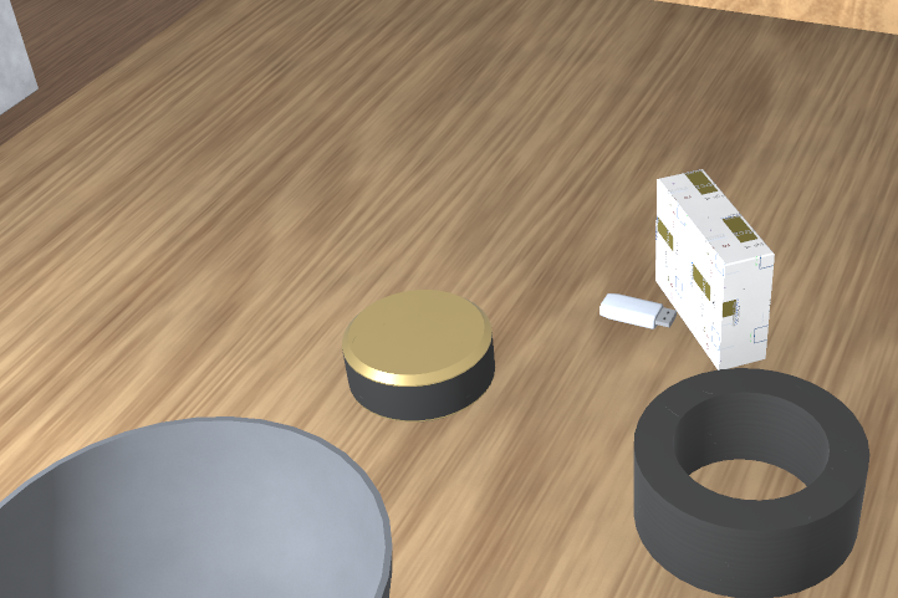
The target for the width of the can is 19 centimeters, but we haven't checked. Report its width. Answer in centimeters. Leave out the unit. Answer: 8.2
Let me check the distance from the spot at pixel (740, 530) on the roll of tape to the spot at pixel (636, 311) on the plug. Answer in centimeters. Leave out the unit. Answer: 22
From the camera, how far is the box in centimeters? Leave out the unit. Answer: 71.3
